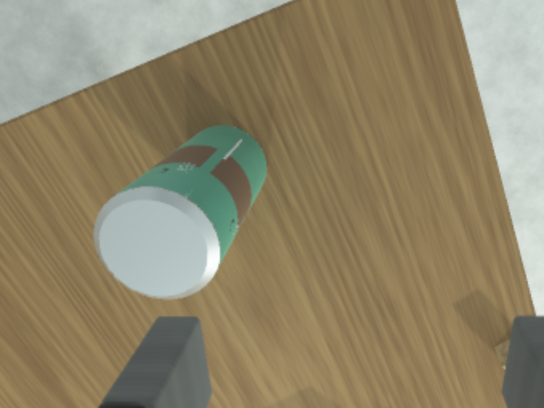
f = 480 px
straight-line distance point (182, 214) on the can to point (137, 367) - 4.3 inches.
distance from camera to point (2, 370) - 17 inches.
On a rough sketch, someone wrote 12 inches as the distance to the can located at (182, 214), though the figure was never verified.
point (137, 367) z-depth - 3.9 inches.
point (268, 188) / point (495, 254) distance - 6.7 inches.
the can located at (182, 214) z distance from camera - 8.1 inches.
